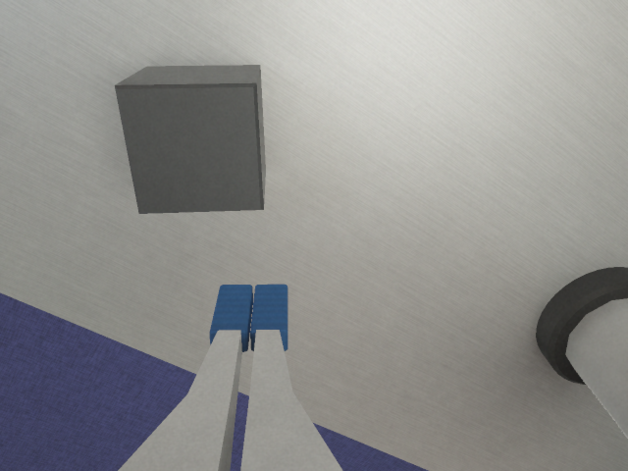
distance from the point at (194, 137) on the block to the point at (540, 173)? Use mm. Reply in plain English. In the real scene, the point at (194, 137) on the block and the point at (540, 173) are separated by 203 millimeters, point to point.
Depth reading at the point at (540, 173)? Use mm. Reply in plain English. In camera coordinates, the point at (540, 173) has a depth of 282 millimeters.
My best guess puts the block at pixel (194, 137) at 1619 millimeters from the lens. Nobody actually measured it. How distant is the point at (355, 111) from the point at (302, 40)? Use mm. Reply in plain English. Going straight from the point at (302, 40) to the point at (355, 111) covers 46 millimeters.
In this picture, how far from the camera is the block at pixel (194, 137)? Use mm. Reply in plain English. The camera sees the block at pixel (194, 137) at a depth of 200 millimeters.
